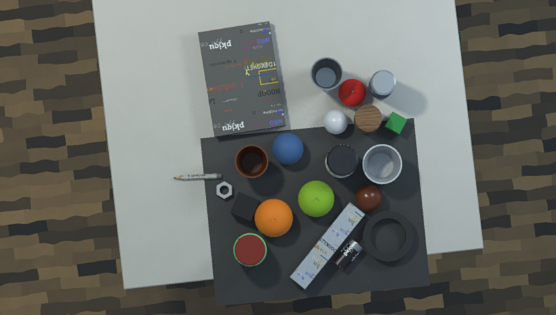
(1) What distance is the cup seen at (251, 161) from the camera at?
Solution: Measured from the camera, the cup seen at (251, 161) is 524 cm away.
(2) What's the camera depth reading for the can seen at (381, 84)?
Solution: Measured from the camera, the can seen at (381, 84) is 512 cm away.
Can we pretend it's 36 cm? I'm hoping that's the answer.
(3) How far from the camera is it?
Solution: The can seen at (381, 84) is at a depth of 512 cm.
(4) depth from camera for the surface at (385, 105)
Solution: The surface at (385, 105) has a depth from the camera of 525 cm.
